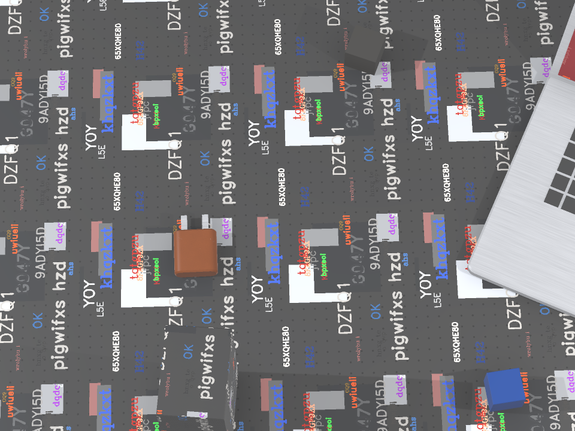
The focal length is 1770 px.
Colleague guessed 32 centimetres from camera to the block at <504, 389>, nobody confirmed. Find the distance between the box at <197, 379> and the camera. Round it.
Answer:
around 162 centimetres
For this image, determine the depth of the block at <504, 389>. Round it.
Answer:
around 175 centimetres
